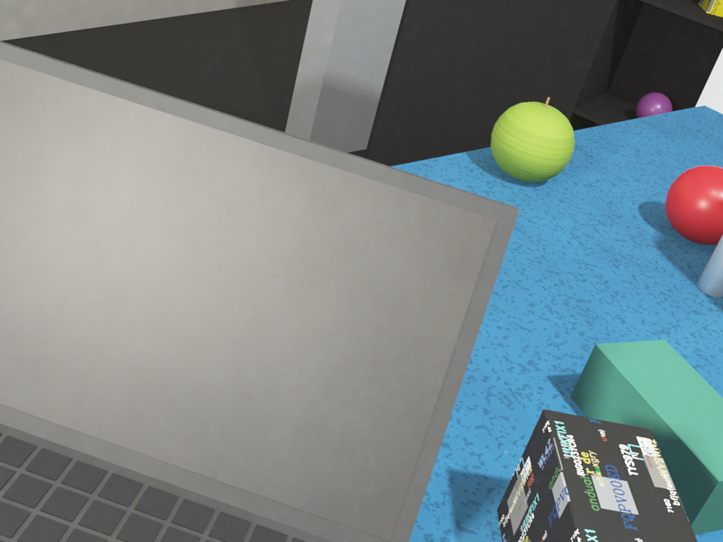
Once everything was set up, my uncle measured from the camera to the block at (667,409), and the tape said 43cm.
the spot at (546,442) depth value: 36cm
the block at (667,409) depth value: 43cm
